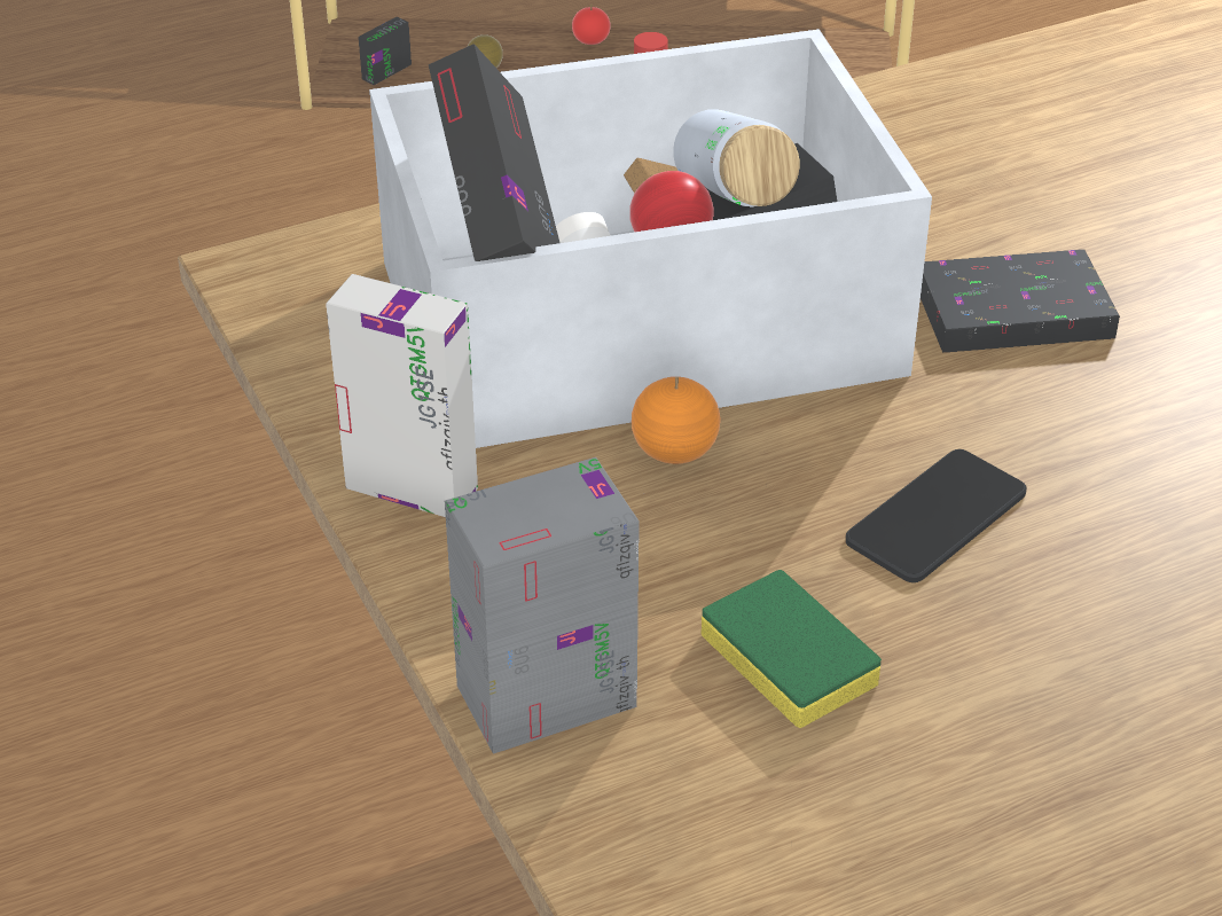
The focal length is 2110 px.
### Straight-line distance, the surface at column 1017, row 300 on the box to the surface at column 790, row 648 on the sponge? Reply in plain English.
The Euclidean distance from the surface at column 1017, row 300 on the box to the surface at column 790, row 648 on the sponge measures 1.5 feet.

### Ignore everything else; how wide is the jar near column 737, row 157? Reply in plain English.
Edge to edge, the jar near column 737, row 157 spans 0.2 feet.

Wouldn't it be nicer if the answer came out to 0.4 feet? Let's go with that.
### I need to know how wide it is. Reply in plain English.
The width of the jar near column 737, row 157 is 0.2 feet.

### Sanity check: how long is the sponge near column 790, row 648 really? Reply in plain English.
The overall length of the sponge near column 790, row 648 works out to 0.4 feet.

